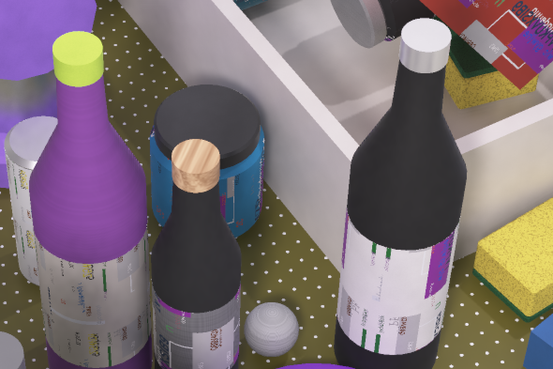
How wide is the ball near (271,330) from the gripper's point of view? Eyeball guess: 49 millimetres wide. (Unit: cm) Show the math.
Distance from the camera ≈ 128.5 cm
Edges: (245, 329), (298, 329)
Apparent size = 298 - 245 = 53 px
Focal length ≈ 1790 px
True size = distance from the camera · apparent size / focal length = 128.5 · 53 / 1790 = 3.8 cm
